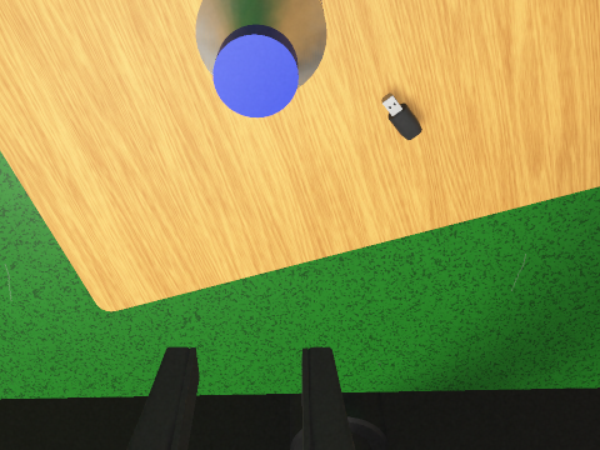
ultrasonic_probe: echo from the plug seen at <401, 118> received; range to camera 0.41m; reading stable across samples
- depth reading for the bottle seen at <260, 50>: 0.22m
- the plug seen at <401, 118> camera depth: 0.41m
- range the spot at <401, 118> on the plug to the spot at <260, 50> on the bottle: 0.21m
